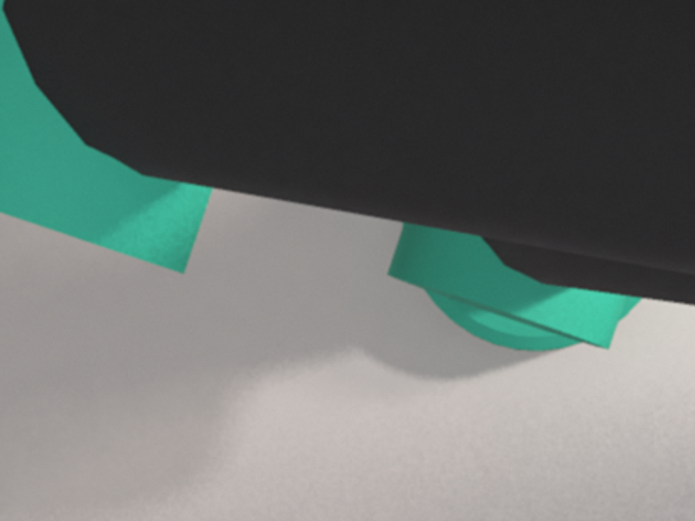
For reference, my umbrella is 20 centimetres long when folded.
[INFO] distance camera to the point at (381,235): 78.4 centimetres
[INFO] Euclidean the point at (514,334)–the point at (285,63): 43.9 centimetres
